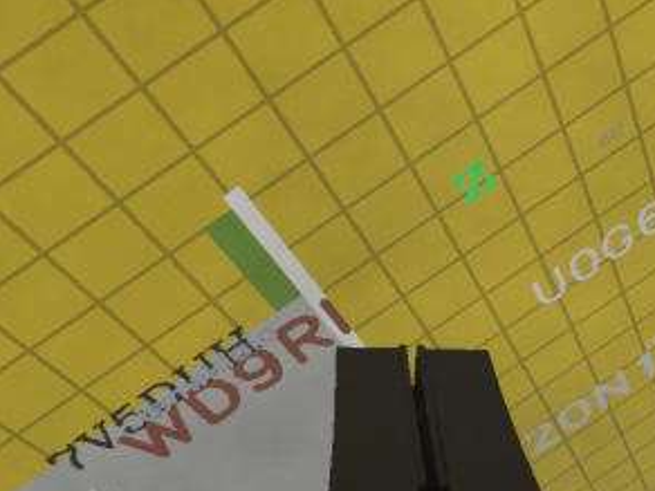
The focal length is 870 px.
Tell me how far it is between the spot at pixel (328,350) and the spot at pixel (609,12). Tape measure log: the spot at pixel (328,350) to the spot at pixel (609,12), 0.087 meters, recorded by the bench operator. I'll go with the given 0.087 meters.
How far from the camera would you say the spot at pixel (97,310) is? 0.154 meters.
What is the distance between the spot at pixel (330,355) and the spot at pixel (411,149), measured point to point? It comes to 0.051 meters.
